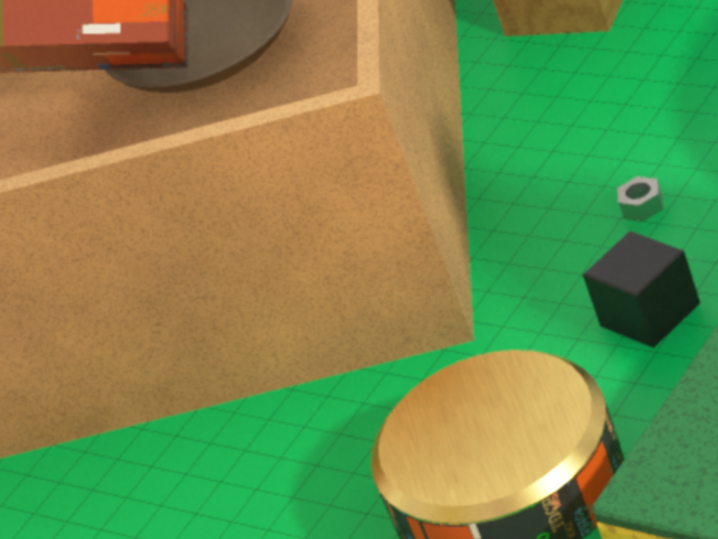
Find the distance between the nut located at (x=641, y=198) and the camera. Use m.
1.073 m.
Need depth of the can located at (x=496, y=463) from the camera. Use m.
0.941 m.
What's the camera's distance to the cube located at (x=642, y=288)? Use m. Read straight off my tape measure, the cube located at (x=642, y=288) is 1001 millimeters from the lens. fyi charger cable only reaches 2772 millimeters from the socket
1.001 m.
